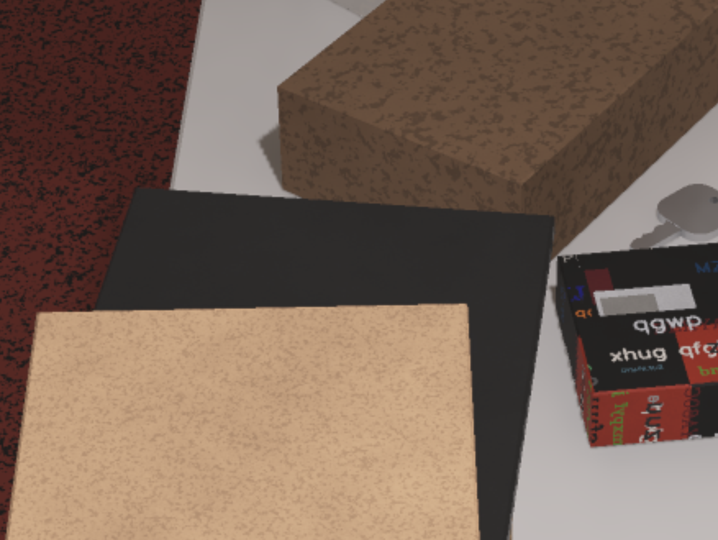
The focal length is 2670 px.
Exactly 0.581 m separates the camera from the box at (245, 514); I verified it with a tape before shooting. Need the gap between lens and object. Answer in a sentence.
The camera is 0.581 m from the box at (245, 514).
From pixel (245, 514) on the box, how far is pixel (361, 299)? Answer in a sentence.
I get 0.129 m.
